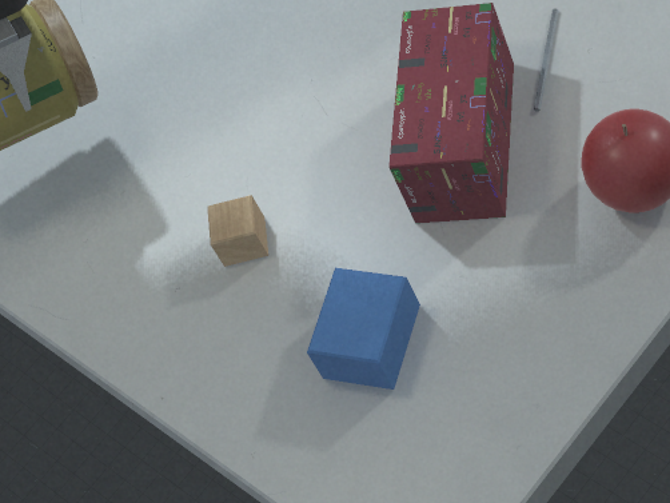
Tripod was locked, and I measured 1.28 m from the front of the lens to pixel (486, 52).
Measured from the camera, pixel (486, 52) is 1.28 m away.
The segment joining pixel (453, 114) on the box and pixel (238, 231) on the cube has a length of 0.17 m.
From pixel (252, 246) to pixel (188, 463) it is 0.92 m.
